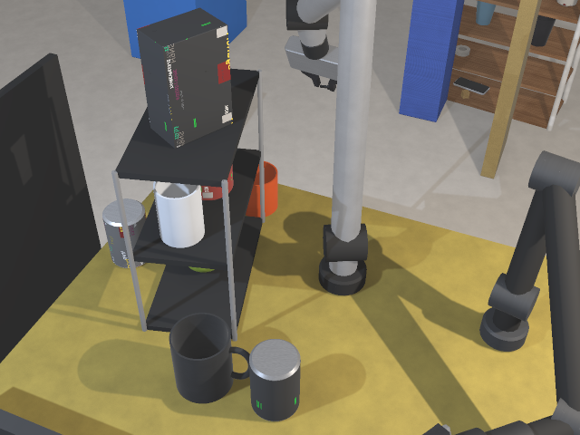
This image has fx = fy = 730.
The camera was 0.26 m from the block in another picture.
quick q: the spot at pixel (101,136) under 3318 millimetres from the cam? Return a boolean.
True

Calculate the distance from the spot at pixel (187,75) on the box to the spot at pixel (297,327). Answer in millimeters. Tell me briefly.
My estimate is 473 millimetres.

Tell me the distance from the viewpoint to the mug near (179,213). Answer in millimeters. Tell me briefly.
Around 1076 millimetres.

